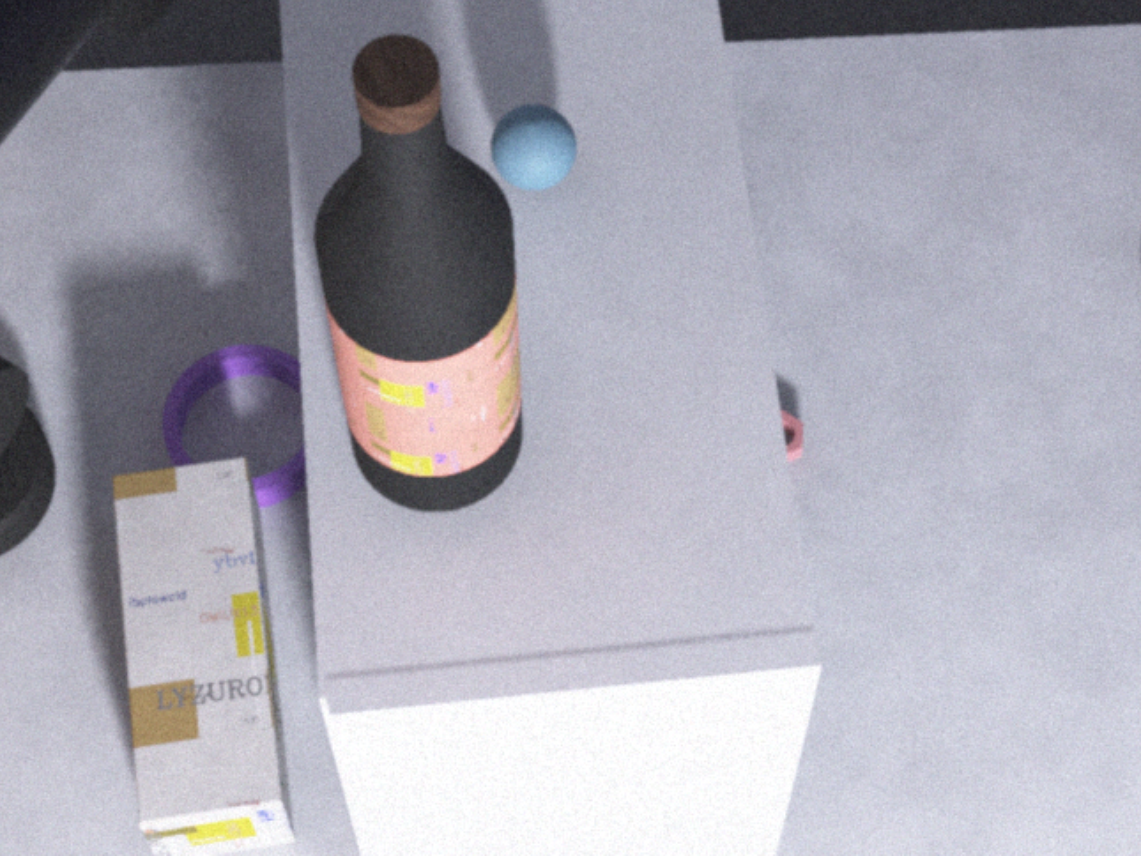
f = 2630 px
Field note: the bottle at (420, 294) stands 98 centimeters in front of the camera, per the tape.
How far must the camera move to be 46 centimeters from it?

That comes to 52 centimeters.

